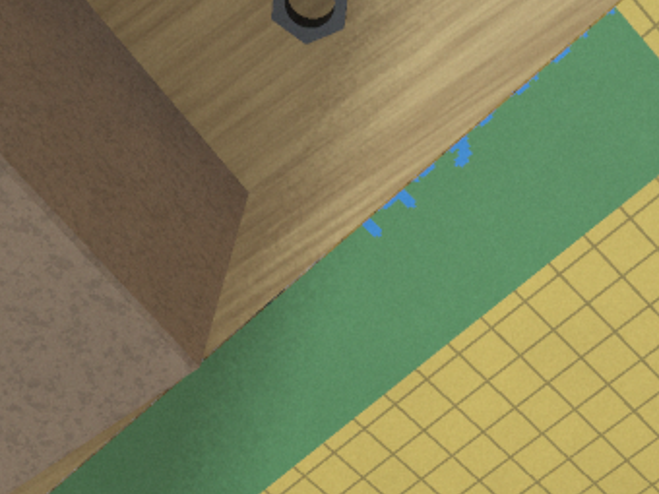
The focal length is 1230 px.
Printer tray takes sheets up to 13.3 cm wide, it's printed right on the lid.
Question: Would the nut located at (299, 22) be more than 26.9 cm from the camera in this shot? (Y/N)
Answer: N

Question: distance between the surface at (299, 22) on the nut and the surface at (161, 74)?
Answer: Approximately 2.9 cm

